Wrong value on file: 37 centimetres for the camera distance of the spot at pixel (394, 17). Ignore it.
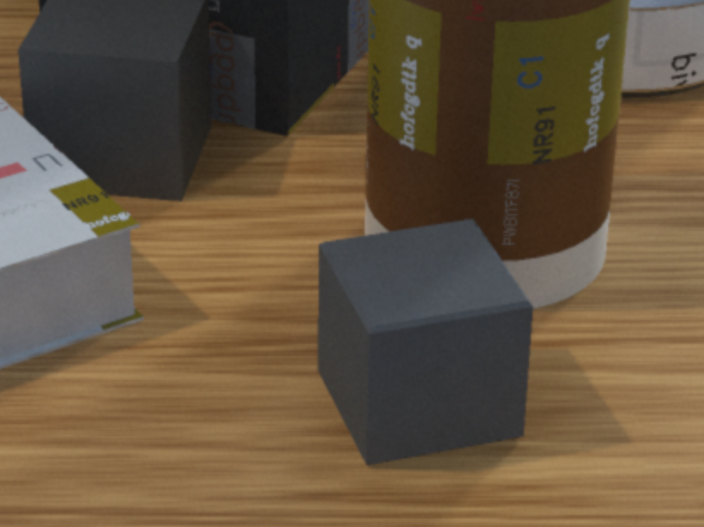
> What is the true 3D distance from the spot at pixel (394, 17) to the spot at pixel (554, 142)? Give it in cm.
4.8 centimetres.
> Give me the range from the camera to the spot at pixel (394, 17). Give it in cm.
50 centimetres.
